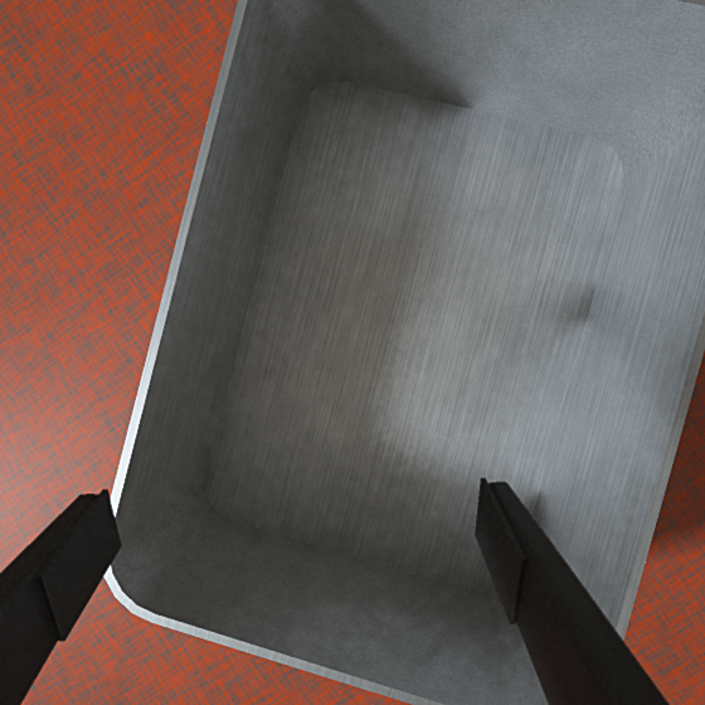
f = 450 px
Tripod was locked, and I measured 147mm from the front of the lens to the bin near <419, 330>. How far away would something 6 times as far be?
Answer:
It works out to 882mm.
